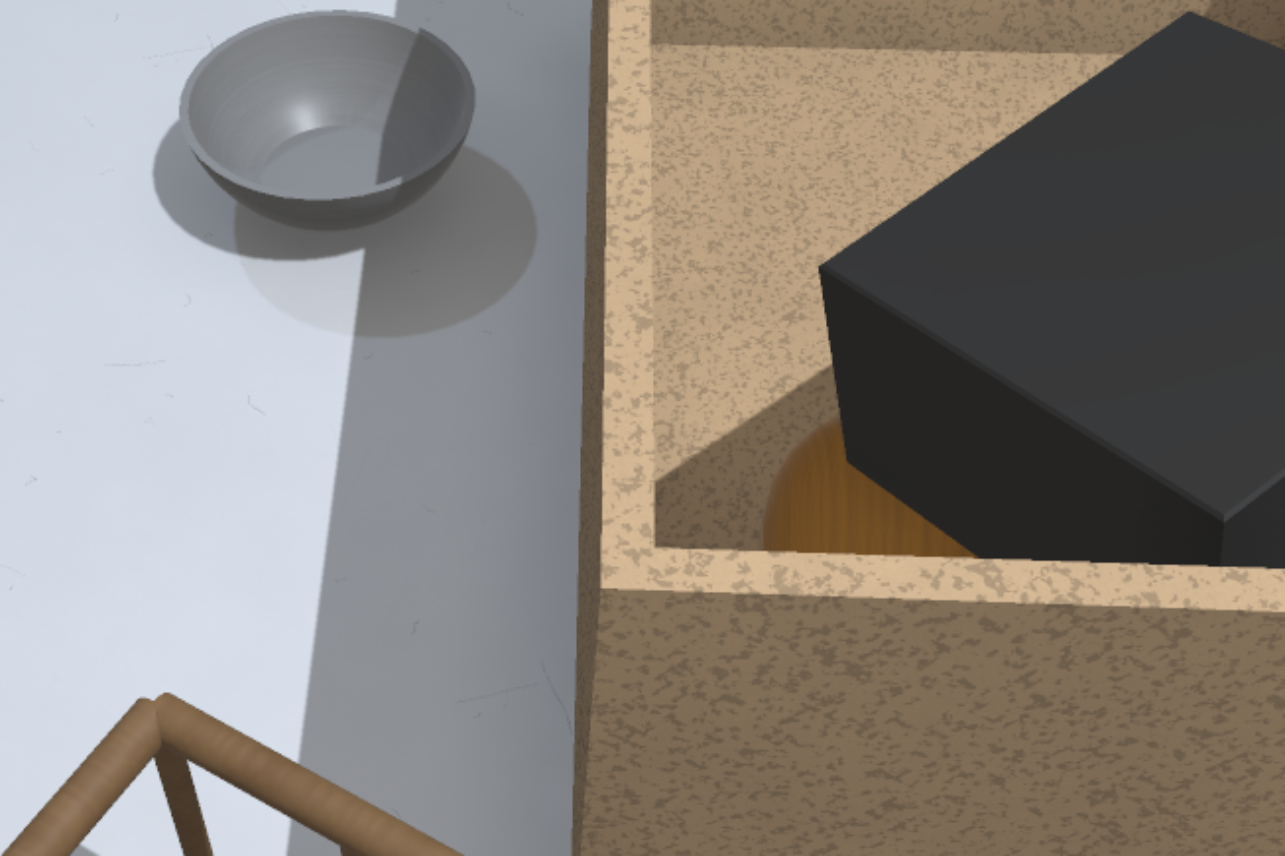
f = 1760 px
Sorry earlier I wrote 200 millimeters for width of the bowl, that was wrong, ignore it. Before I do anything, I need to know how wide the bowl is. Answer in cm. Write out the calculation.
Depth ≈ 57.4 cm
Edges: (182, 121), (471, 121)
Apparent size = 471 - 182 = 289 px
True size = depth * apparent size / focal length = 57.4 * 289 / 1760 = 9.4 cm
